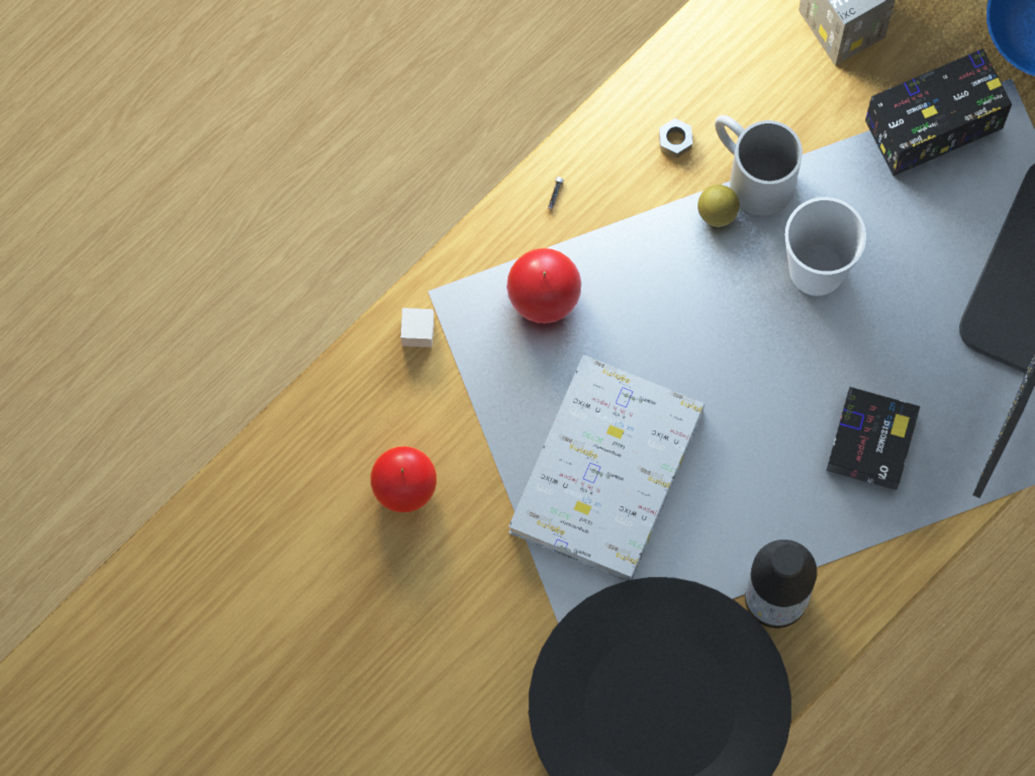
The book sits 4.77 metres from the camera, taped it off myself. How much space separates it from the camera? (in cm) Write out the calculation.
Depth = 477.0 cm, as given
There's nothing to calculate: the depth is 477.0 cm.
